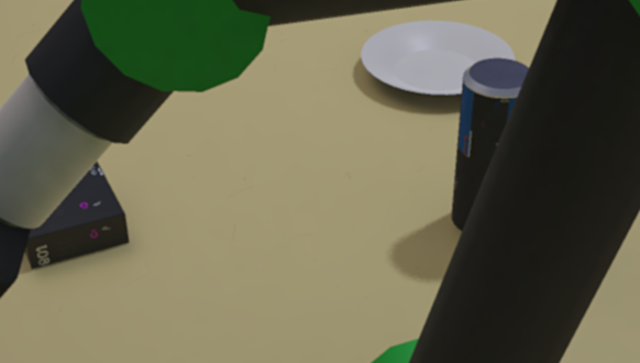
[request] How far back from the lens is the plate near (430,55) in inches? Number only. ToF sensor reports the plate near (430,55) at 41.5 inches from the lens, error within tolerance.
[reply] 41.5
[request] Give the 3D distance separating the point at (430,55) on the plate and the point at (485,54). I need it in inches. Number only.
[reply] 2.1
